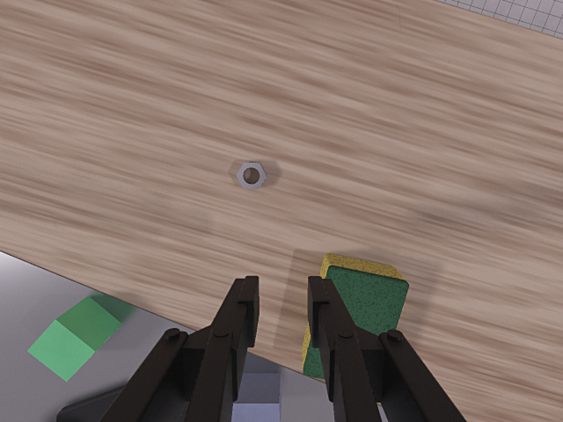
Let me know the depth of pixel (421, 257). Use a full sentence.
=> Along the camera's viewing axis, pixel (421, 257) is 245 mm out.
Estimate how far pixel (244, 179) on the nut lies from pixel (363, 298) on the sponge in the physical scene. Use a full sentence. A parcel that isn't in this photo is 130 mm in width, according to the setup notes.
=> A string stretched from pixel (363, 298) on the sponge to pixel (244, 179) on the nut would measure 120 mm.
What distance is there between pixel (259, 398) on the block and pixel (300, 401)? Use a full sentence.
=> The straight-line distance between pixel (259, 398) on the block and pixel (300, 401) is 51 mm.
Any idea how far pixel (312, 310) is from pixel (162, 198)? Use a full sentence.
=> A straight line from pixel (312, 310) to pixel (162, 198) would be 167 mm long.
